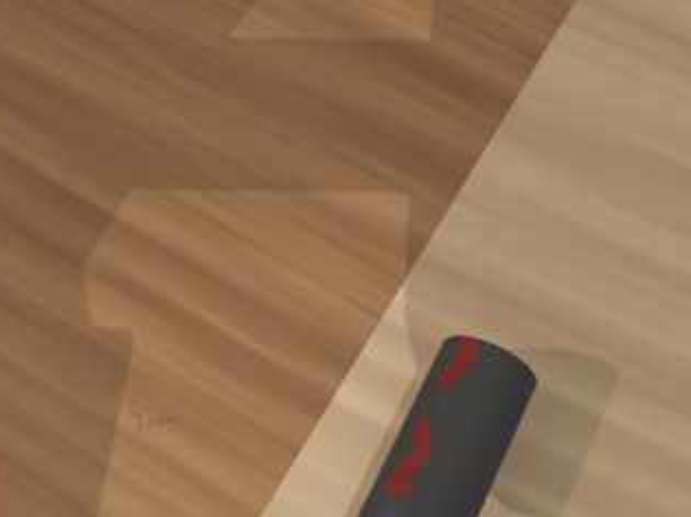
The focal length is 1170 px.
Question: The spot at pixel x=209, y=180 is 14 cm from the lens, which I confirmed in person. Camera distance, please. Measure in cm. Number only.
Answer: 14

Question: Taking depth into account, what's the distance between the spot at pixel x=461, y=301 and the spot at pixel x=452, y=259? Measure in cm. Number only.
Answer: 0.5

